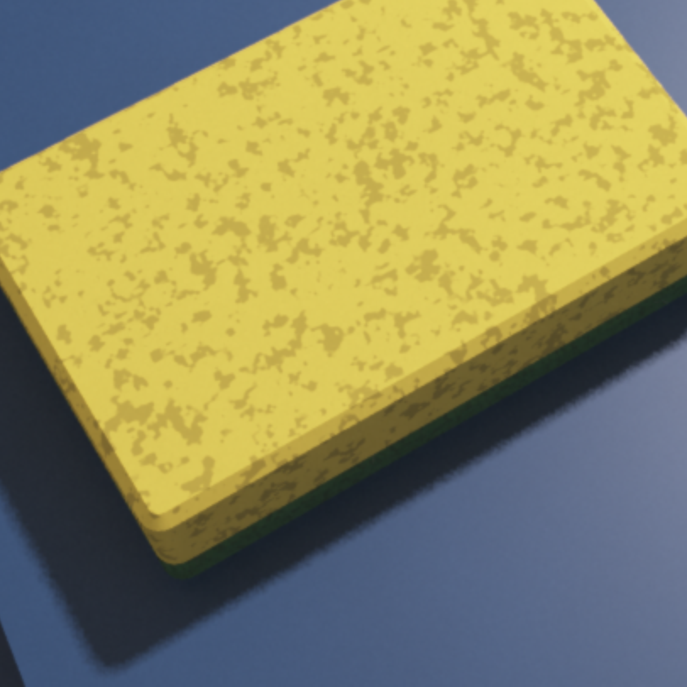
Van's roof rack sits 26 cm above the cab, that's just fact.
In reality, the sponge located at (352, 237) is 8 cm wide.
